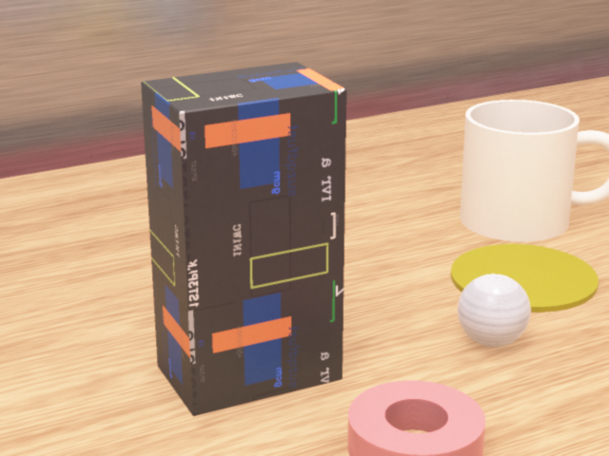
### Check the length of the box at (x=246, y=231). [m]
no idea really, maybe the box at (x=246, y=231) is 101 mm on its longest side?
0.179 m

